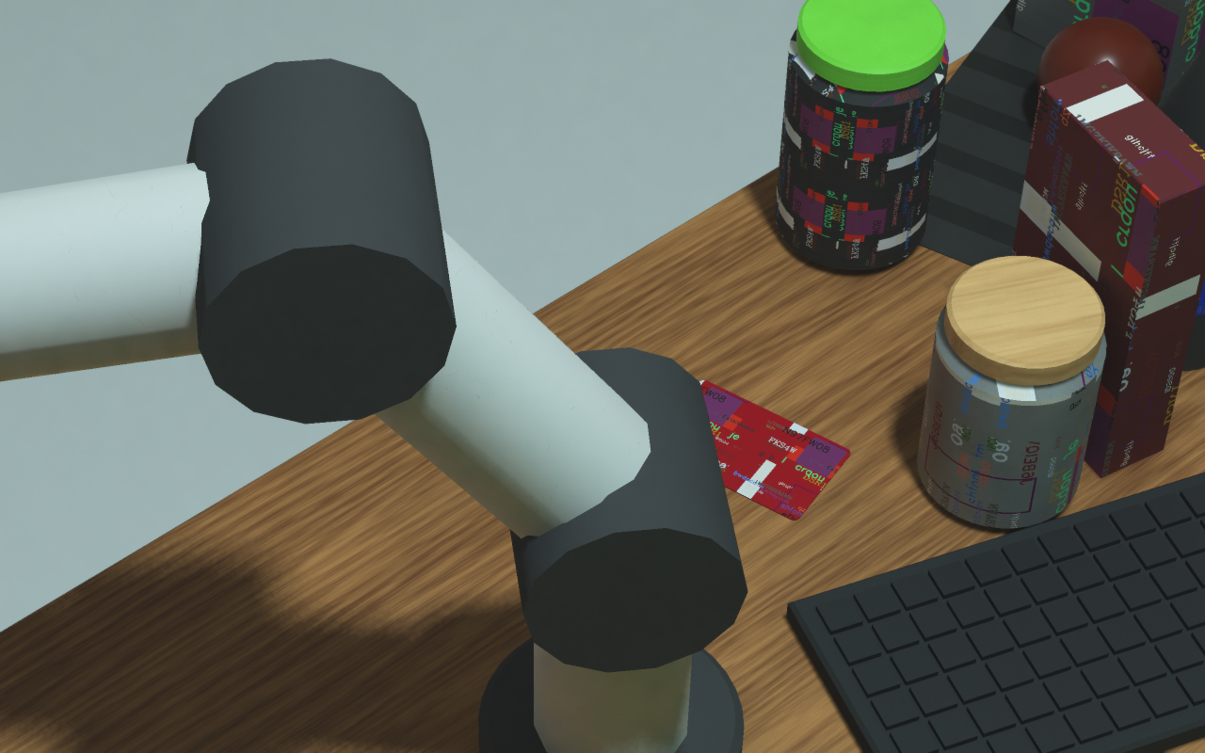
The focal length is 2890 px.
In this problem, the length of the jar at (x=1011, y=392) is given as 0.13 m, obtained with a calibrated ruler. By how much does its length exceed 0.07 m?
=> 0.06 m
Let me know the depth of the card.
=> about 1.4 m
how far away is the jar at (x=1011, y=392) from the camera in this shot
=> about 1.3 m
